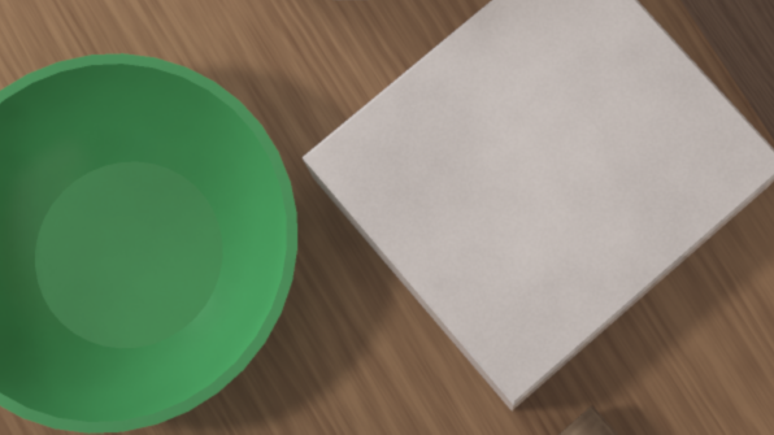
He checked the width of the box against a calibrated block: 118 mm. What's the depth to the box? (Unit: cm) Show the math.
Actual size = 11.8 cm, as given
Edge pixels: (405, 285), (678, 47)
Size in the image = sqrt((678 - 405)**2 + (285 - 47)**2) = 362 px
Focal length ~ 1680 px
Depth = focal length * actual size / size in the image = 1680 * 11.8 / 362 = 54.8 cm
